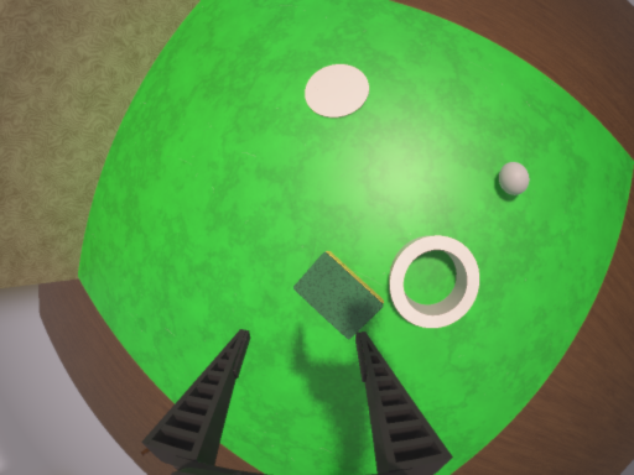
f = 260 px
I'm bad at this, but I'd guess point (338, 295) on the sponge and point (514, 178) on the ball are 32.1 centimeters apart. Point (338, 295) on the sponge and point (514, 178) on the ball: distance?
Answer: Approx. 26.4 centimeters
